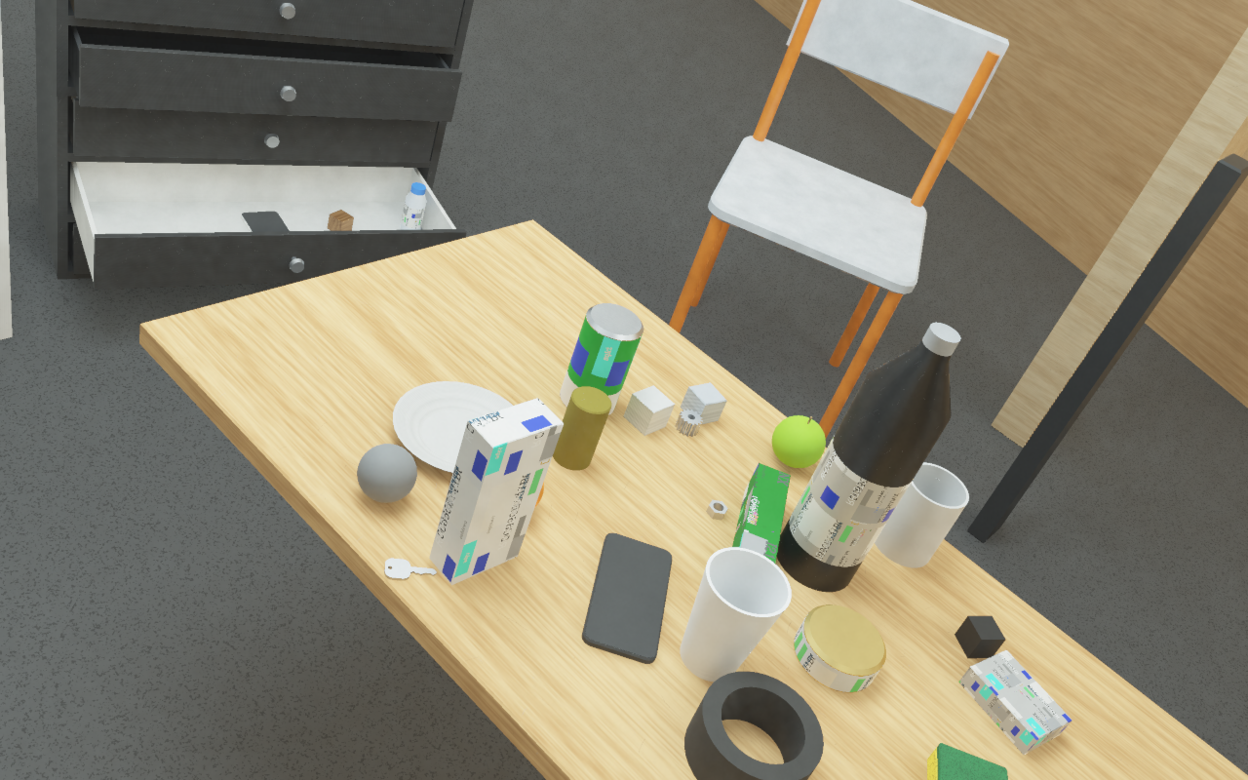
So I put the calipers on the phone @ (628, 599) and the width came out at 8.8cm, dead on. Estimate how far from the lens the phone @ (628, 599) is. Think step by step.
True size = 8.8 cm (from the question)
Edge pixels: (593, 589), (664, 606)
Size in the image = sqrt((664 - 593)**2 + (606 - 589)**2) = 73 px
Focal length ~ 1130 px
Distance = focal length * true size / size in the image = 1130 * 8.8 / 73 = 136.2 cm
